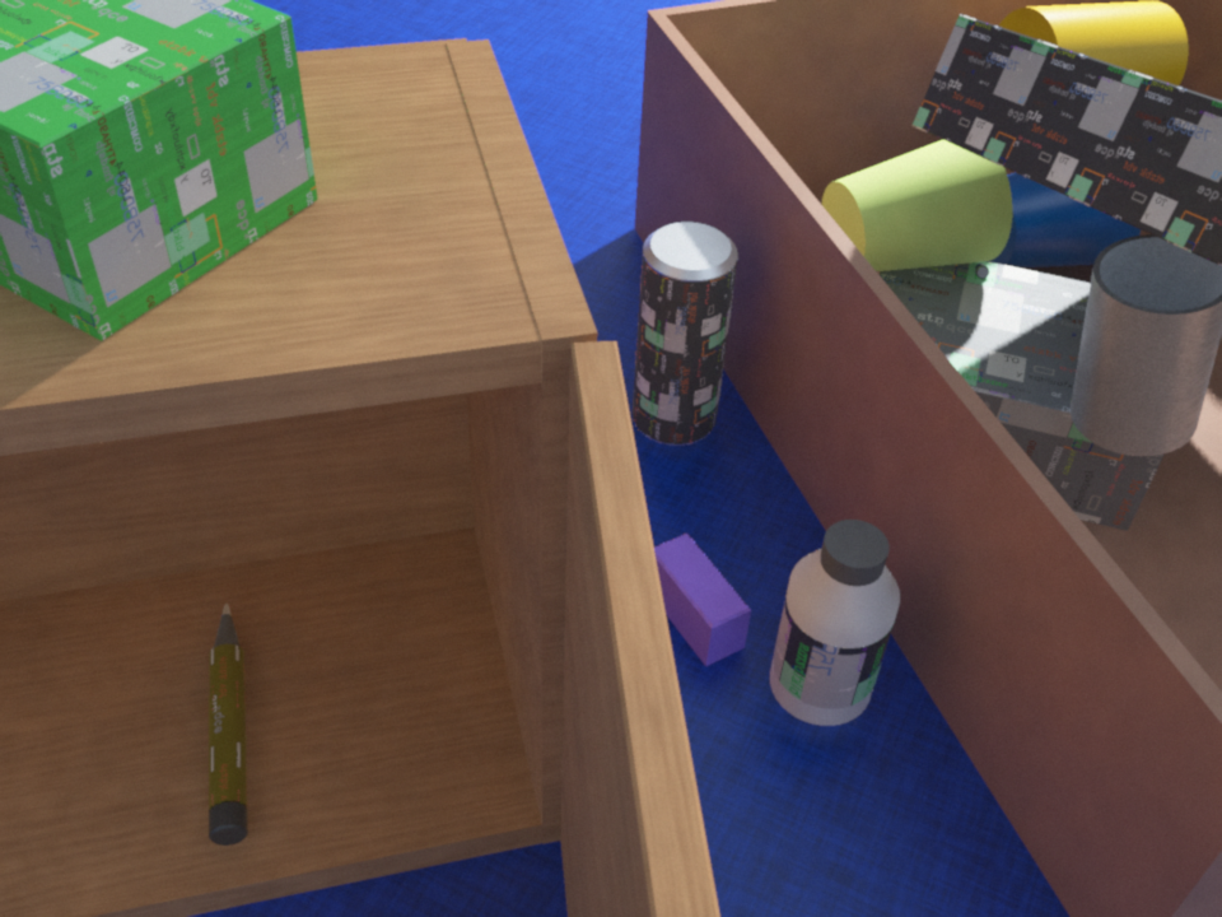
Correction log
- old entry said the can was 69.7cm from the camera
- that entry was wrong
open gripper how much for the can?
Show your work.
Distance ~ 74.0 cm
Edge pixels: (638, 331), (726, 337)
Size in pixels = sqrt((726 - 638)**2 + (337 - 331)**2) = 88 px
Focal length ~ 1290 px
True size = distance * size in pixels / focal length = 74.0 * 88 / 1290 = 5.0 cm
